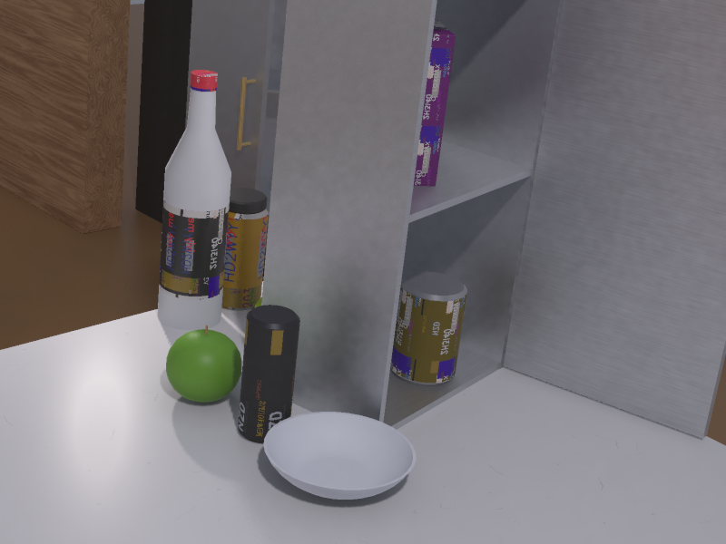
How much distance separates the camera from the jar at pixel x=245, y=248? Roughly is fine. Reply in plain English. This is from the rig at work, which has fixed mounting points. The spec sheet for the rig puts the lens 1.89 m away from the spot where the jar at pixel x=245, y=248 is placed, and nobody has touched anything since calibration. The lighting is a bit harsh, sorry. The distance between the lens and the jar at pixel x=245, y=248 is 1.89 m.
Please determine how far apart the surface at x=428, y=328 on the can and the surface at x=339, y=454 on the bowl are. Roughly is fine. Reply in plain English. From the surface at x=428, y=328 on the can to the surface at x=339, y=454 on the bowl it is 0.23 m.
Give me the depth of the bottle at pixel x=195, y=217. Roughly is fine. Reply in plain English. The depth of the bottle at pixel x=195, y=217 is 1.79 m.
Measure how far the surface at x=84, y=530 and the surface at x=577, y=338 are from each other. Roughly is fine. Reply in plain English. A straight line from the surface at x=84, y=530 to the surface at x=577, y=338 would be 0.72 m long.
